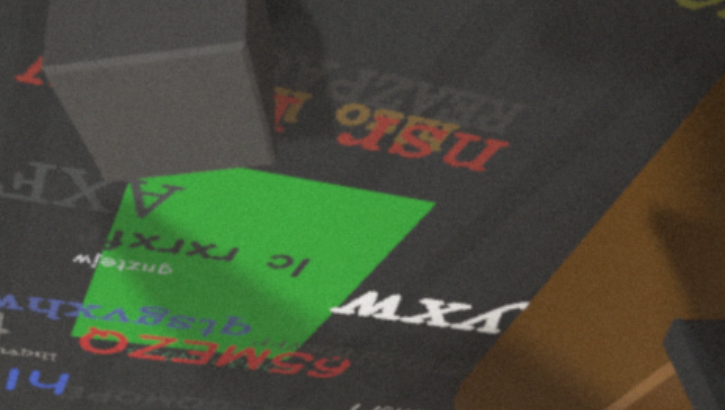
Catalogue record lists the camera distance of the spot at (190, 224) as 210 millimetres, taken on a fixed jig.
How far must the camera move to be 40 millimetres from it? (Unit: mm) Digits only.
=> 170
